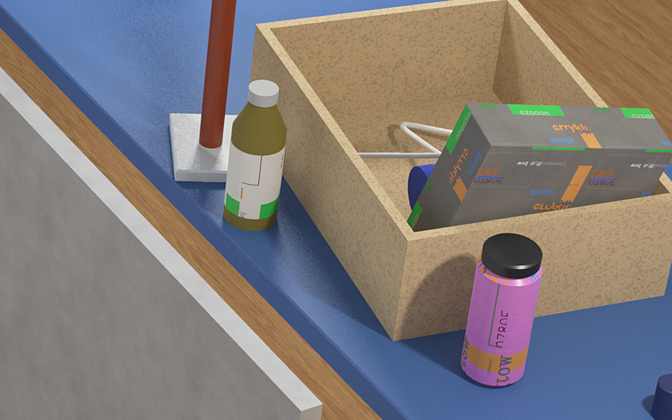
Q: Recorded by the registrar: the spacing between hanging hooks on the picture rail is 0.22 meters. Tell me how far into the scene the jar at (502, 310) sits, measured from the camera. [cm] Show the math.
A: Actual size ≈ 6.0 cm
Opposite edges: (470, 304), (534, 315)
Apparent size = √((534 − 470)² + (315 − 304)²) = 65 px
Focal length ≈ 2770 px
Distance = focal length × actual size ÷ apparent size = 2770 × 6.0 ÷ 65 = 255.7 cm
